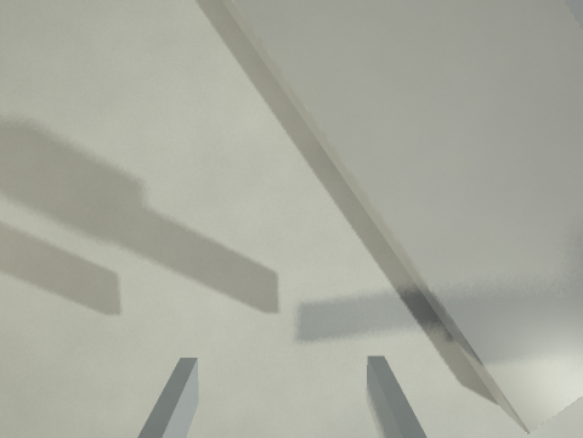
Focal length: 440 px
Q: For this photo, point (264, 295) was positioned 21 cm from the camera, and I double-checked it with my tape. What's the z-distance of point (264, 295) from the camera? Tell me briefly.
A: You said it's 21 cm.
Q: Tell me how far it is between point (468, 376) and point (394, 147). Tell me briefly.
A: It comes to 12 cm.
